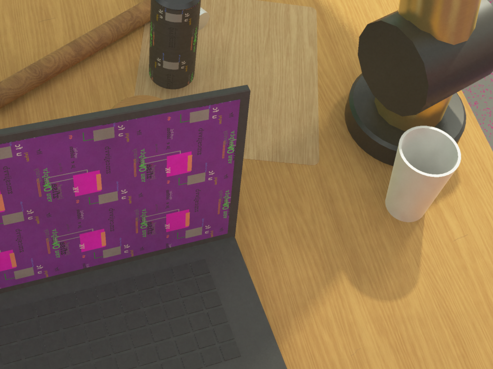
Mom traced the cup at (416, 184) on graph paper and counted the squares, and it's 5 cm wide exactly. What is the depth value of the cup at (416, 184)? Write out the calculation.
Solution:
Physical size ≈ 5.0 cm (as stated)
Opposite edges: (393, 168), (447, 181)
Apparent size = √((447 - 393)² + (181 - 168)²) = 56 px
Focal length ≈ 870 px
Distance from the camera = focal length × physical size / apparent size = 870 × 5.0 / 56 = 77.7 cm
